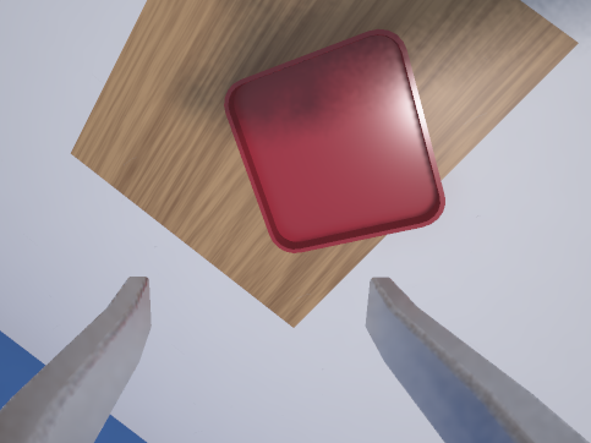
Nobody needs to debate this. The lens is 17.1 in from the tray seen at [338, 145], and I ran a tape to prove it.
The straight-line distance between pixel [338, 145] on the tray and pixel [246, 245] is 6.4 in.
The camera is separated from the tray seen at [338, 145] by 17.1 in.
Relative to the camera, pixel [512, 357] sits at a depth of 19.7 in.
